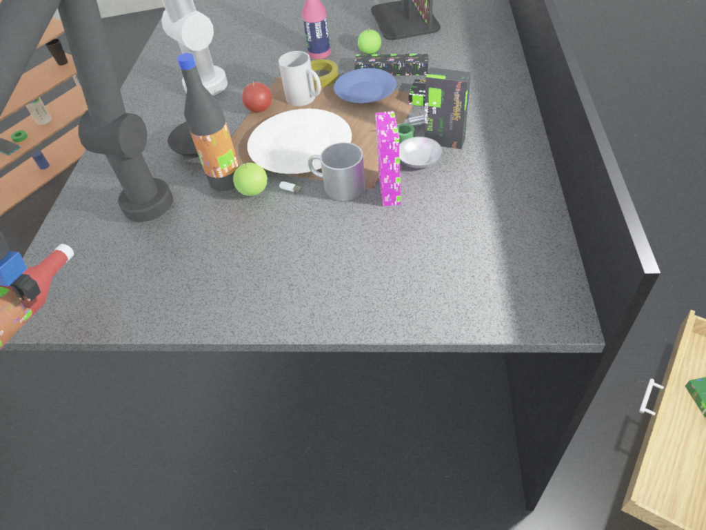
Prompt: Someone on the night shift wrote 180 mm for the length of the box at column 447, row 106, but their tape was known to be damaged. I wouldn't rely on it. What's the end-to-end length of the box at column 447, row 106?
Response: Around 172 mm

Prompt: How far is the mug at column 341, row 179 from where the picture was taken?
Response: Around 1142 mm

